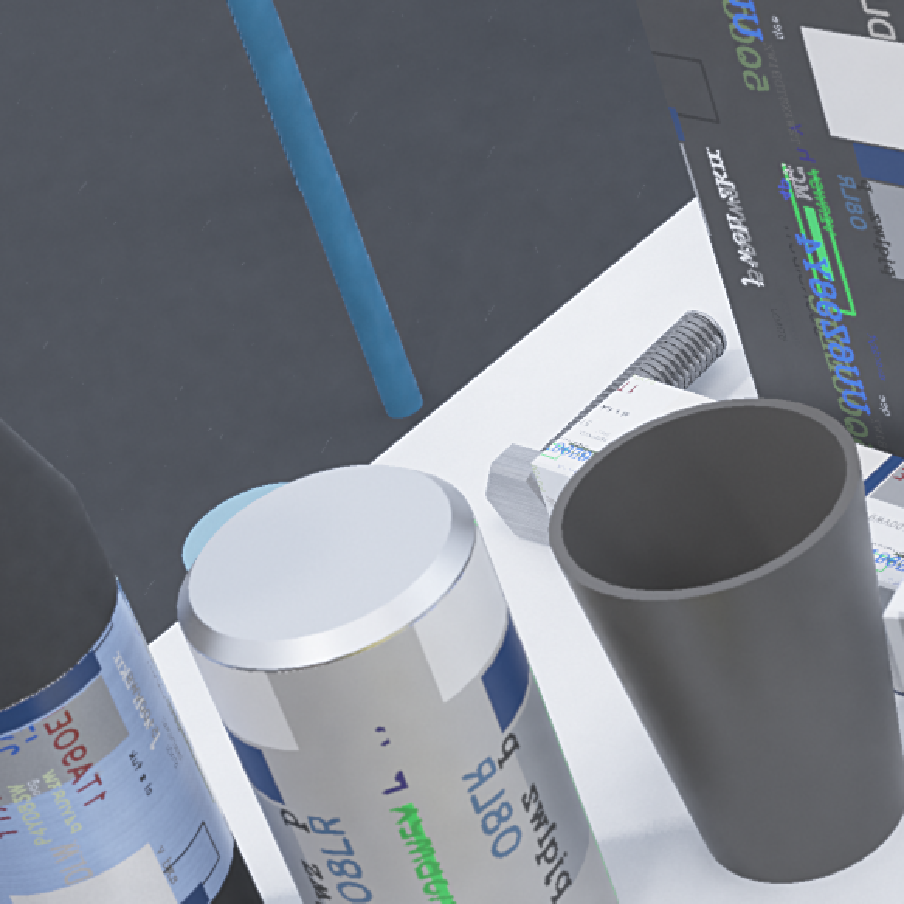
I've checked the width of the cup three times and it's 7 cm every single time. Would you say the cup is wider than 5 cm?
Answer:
Yes
